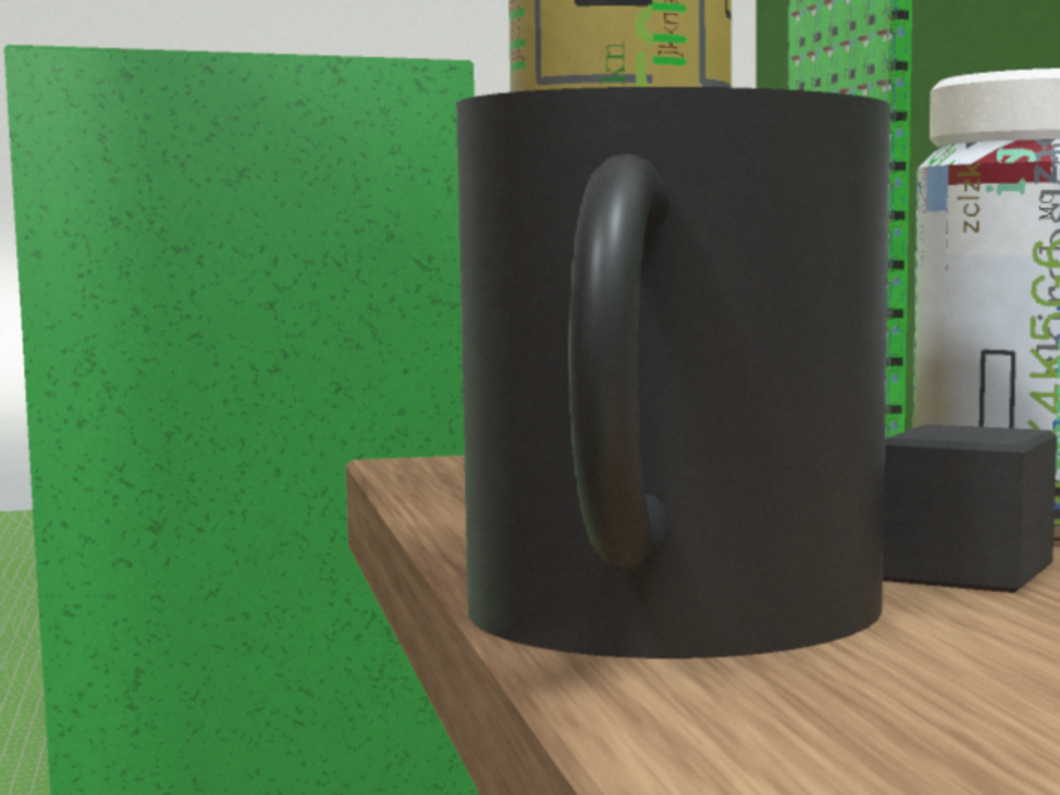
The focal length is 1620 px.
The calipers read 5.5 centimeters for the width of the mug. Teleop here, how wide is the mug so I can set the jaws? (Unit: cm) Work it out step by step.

Actual span = 5.5 cm (as stated)
Answer: 5.5 cm
